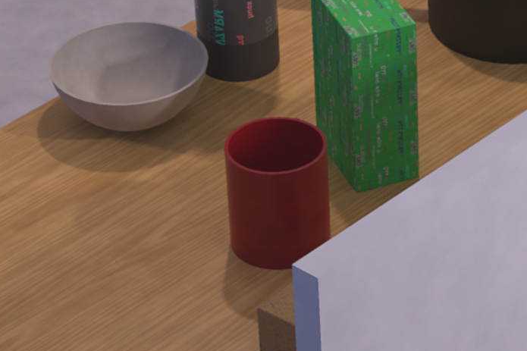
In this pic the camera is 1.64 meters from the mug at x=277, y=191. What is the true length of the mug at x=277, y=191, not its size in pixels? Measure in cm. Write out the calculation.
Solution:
Depth = 164.0 cm, as given
Edge pixels: (274, 117), (280, 269)
Span in the image = sqrt((280 - 274)^2 + (269 - 117)^2) = 152 px
Focal length ≈ 2710 px
True span = depth * span in the image / focal length = 164.0 * 152 / 2710 = 9.2 cm
